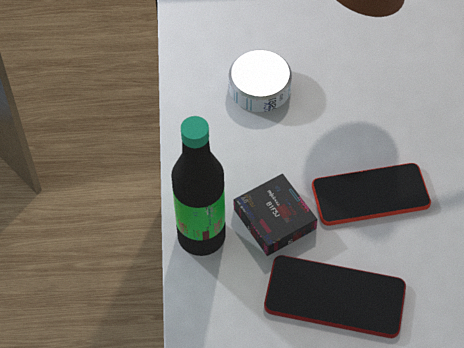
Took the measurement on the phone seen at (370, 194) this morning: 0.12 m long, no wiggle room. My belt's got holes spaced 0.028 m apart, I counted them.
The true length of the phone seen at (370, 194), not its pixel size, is 0.12 m.
